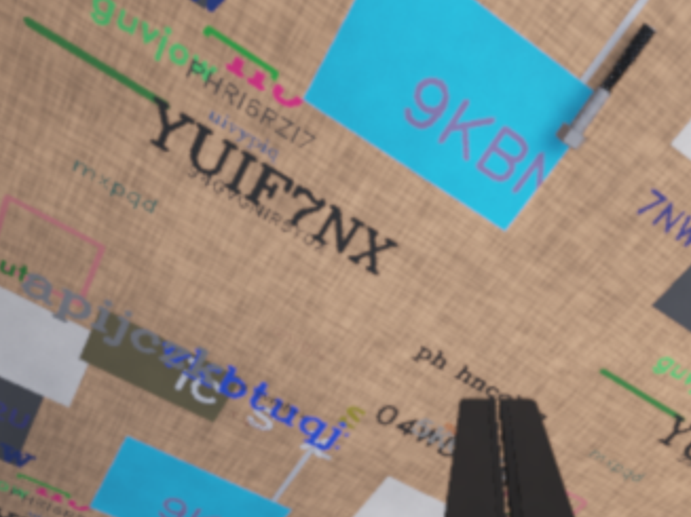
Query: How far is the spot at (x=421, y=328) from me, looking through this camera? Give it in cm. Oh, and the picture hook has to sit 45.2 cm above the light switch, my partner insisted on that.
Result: Approximately 18.9 cm.
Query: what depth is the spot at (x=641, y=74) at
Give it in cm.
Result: Maybe 13.4 cm.
